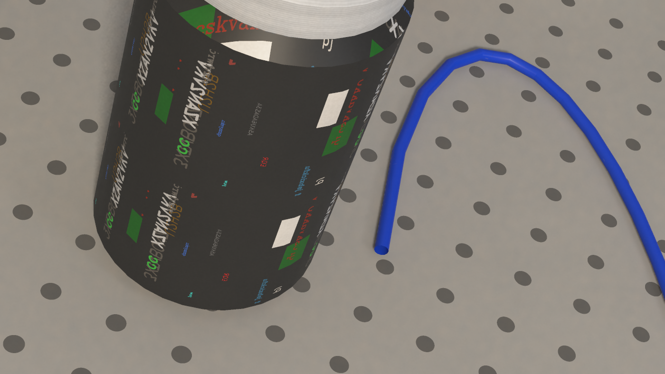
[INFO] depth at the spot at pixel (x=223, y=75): 35 cm
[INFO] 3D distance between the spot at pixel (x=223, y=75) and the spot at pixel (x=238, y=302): 10 cm
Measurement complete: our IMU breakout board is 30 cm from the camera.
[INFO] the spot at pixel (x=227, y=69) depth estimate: 35 cm
